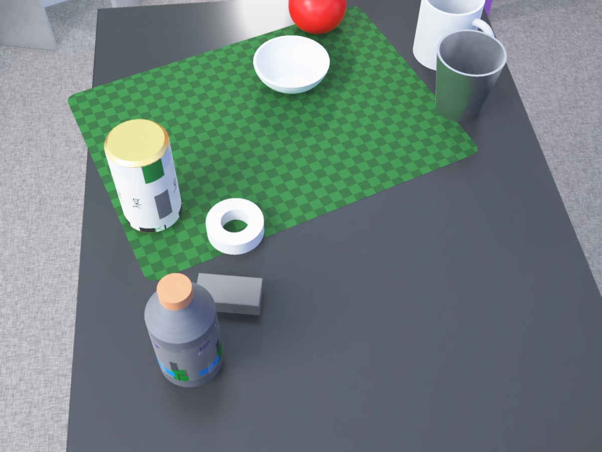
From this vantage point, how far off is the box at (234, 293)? 76.2 centimeters
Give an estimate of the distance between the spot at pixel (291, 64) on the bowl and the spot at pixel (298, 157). 16.4 centimeters
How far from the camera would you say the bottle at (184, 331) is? 64.3 centimeters
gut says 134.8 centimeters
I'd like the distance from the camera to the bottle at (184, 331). 64.3 centimeters
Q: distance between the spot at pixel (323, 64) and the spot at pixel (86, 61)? 139.4 centimeters
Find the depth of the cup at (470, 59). 93.1 centimeters
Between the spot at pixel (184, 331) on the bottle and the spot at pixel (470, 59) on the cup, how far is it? 52.5 centimeters
